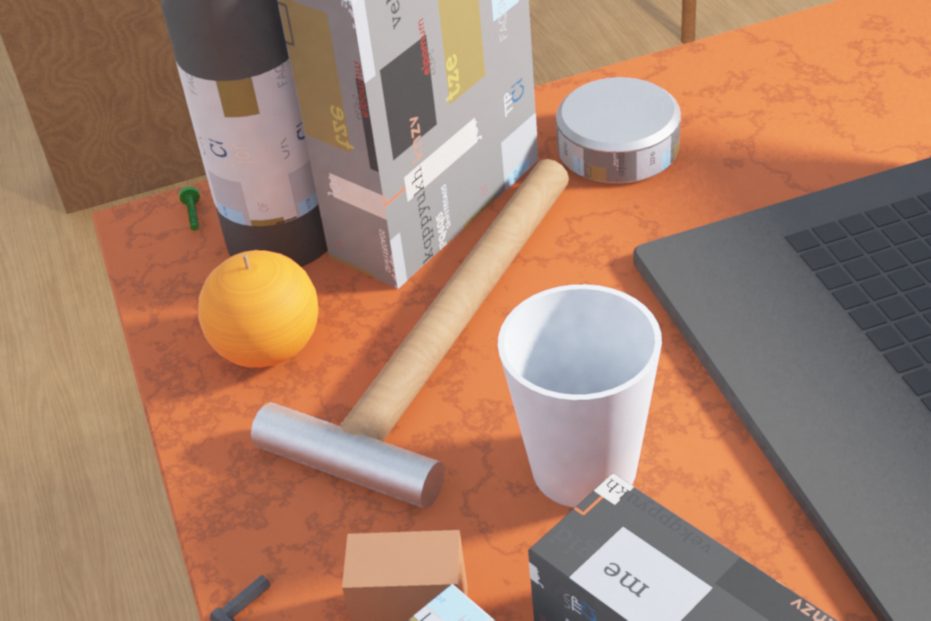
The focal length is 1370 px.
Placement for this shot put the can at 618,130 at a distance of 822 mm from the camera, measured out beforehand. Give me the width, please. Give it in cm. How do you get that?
Distance from the camera = 82.2 cm (as stated)
Opposite edges: (556, 131), (679, 131)
Span in the image = 679 − 556 = 123 px
True span = distance from the camera × span in the image ÷ focal length = 82.2 × 123 ÷ 1370 = 7.4 cm
